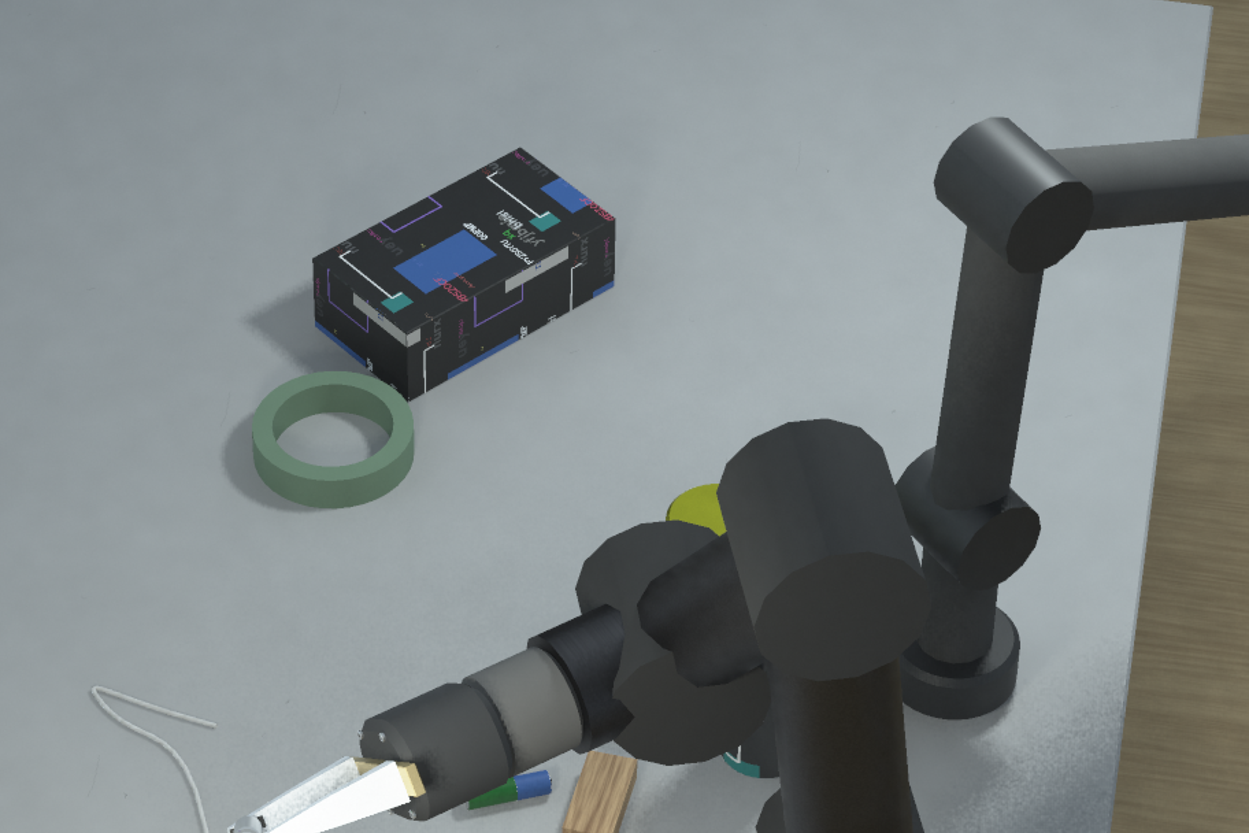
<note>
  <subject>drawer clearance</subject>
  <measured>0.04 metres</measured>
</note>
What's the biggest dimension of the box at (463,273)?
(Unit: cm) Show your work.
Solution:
Distance ~ 290.2 cm
Edges: (337, 343), (590, 200)
Size in pixels = sqrt((590 - 337)**2 + (343 - 200)**2) = 291 px
Focal length ~ 4470 px
Physical size = distance * size in pixels / focal length = 290.2 * 291 / 4470 = 18.9 cm
